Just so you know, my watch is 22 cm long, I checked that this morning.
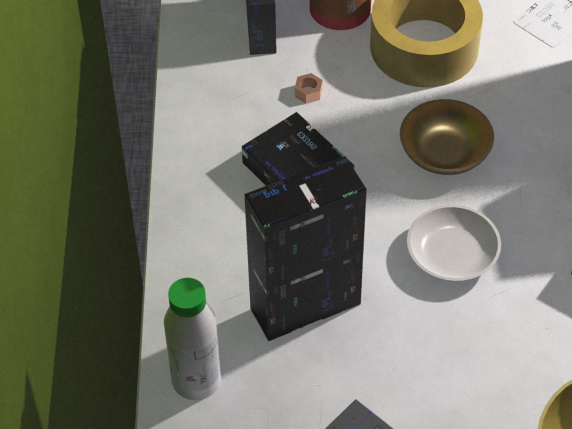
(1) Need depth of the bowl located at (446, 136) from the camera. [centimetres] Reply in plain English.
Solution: 151 cm from the camera.
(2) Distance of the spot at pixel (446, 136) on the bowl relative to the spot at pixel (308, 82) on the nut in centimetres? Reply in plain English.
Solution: Estimated: 15 cm.
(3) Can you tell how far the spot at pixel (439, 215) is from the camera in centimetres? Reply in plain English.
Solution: 144 cm or so.
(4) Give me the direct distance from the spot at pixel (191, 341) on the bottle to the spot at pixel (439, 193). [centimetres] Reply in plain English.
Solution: approx 33 cm
